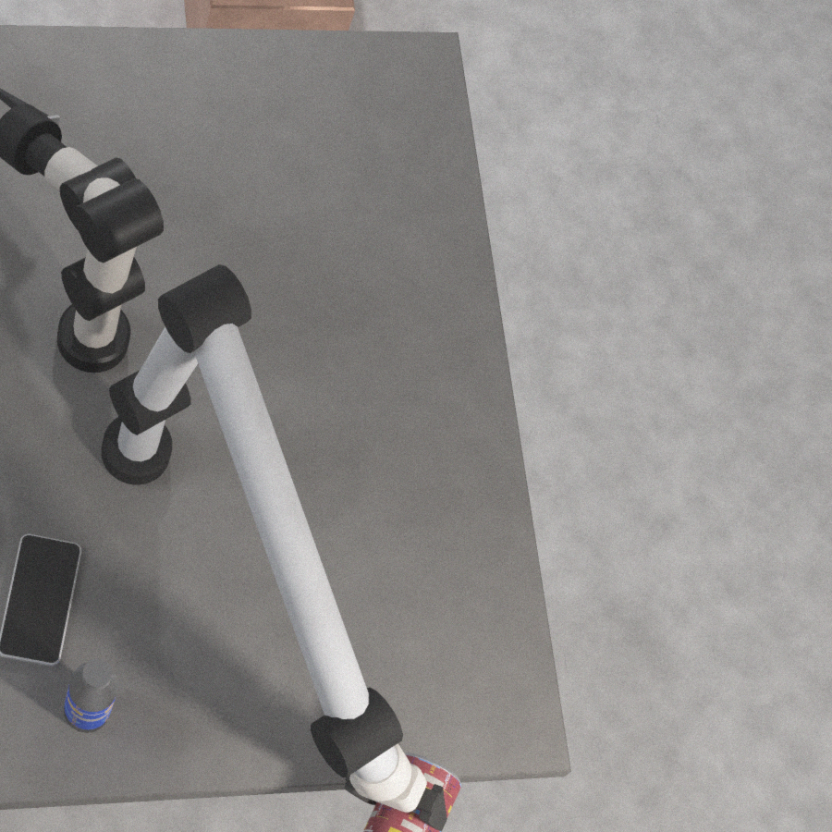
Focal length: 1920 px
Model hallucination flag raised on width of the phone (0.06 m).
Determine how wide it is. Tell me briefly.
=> I'd say 0.07 m.
